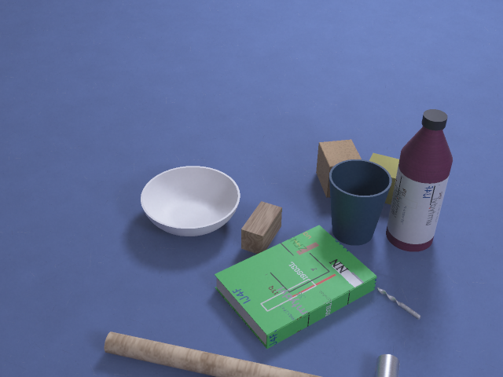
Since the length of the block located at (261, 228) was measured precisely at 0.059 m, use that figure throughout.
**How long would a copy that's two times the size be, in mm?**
118mm.

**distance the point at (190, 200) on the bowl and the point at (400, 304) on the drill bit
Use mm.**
271mm.

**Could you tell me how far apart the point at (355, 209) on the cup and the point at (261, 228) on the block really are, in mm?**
102mm.

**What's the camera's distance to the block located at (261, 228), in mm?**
702mm.

